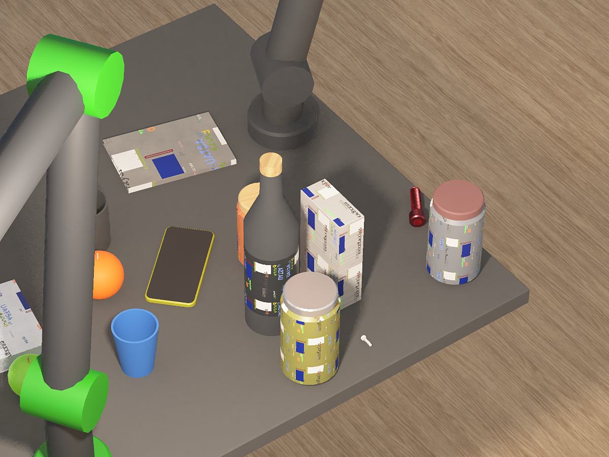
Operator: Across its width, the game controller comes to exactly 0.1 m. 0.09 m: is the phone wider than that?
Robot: No.
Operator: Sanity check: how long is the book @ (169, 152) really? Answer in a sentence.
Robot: The overall length of the book @ (169, 152) works out to 0.18 m.
